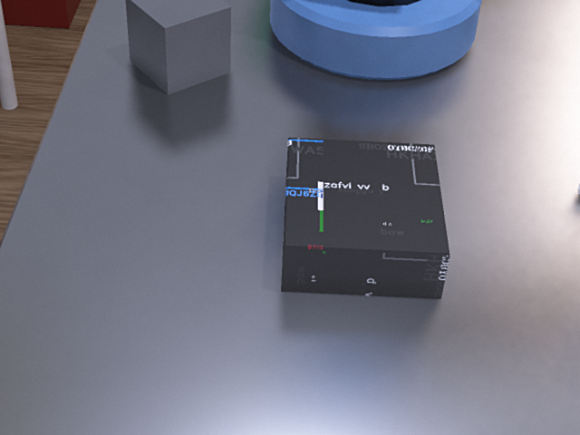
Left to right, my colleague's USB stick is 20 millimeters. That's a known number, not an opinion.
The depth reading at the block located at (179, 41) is 541 millimeters.
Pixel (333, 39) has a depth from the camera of 563 millimeters.
